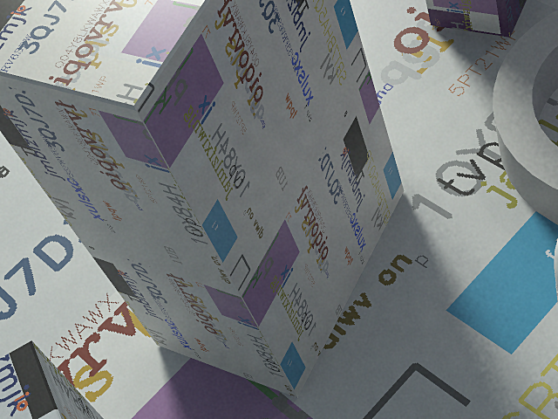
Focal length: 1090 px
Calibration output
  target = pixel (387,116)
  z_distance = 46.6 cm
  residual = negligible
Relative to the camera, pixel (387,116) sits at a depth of 46.6 cm.
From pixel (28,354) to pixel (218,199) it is 8.5 cm.
